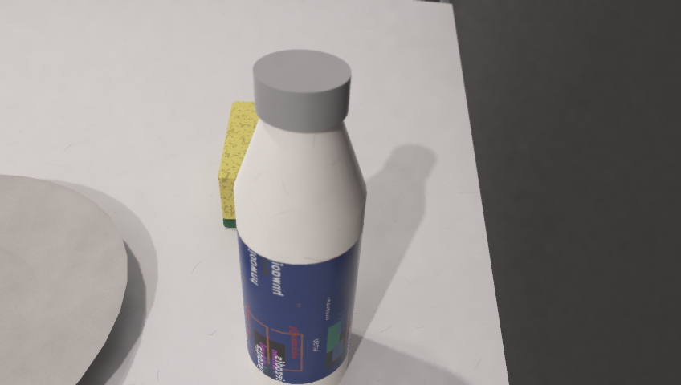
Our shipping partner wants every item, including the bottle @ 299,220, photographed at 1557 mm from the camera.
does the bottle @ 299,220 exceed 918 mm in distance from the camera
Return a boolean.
false

